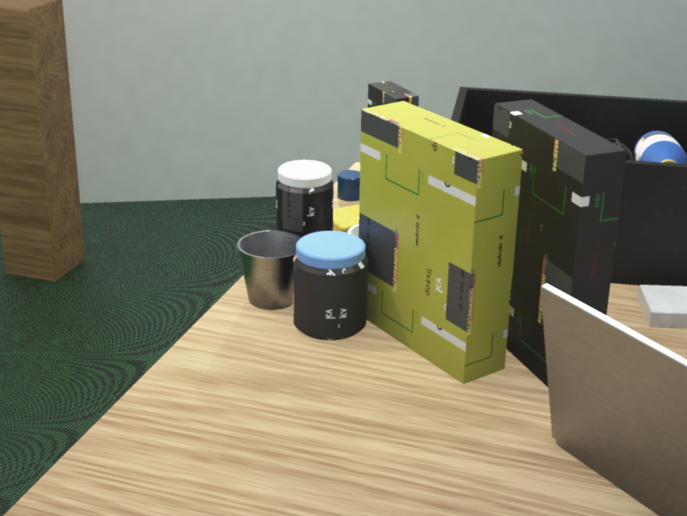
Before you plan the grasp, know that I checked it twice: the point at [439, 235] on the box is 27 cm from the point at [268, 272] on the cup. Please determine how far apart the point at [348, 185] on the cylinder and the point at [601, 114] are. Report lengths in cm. 43 centimetres
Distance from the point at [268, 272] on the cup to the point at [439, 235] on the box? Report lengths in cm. It comes to 27 centimetres.
